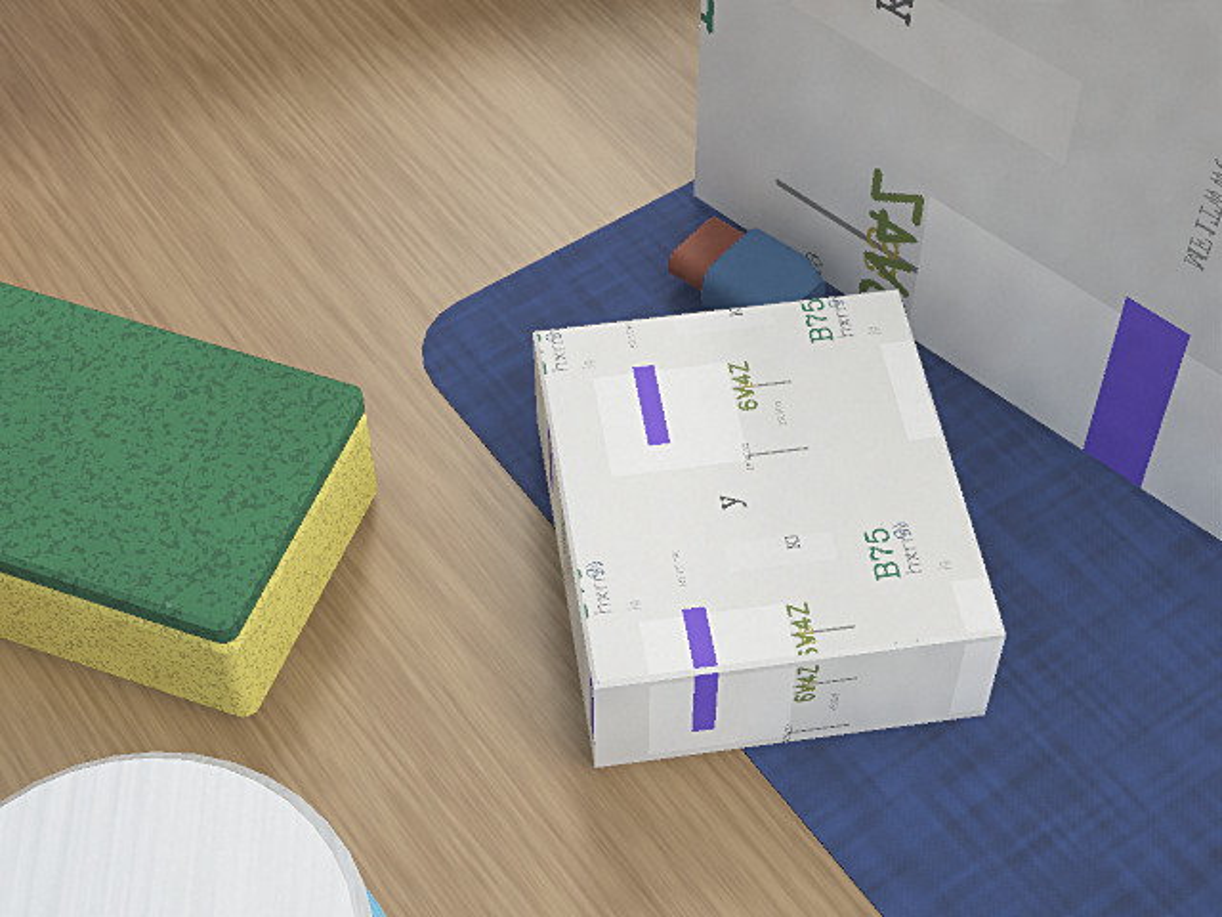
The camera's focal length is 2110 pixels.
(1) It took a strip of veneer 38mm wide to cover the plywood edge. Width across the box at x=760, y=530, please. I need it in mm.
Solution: My estimate is 70 mm.
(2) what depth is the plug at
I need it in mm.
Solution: Roughly 422 mm.
